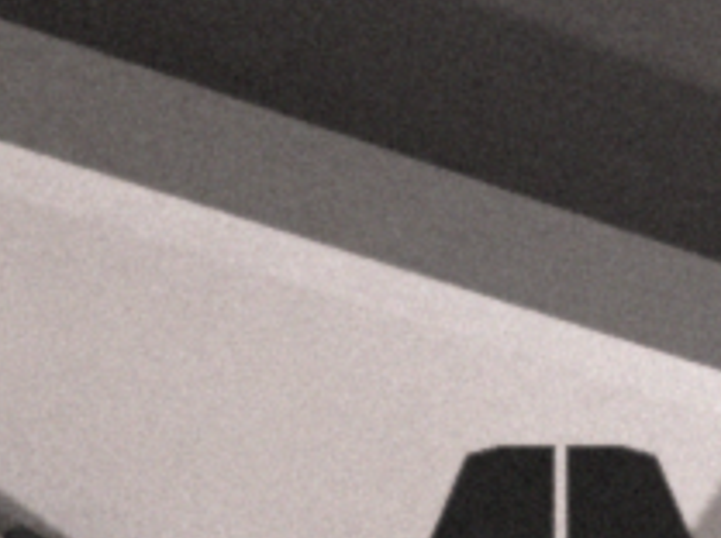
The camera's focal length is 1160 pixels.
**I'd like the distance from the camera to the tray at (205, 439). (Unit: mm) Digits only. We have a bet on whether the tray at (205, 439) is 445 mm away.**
144

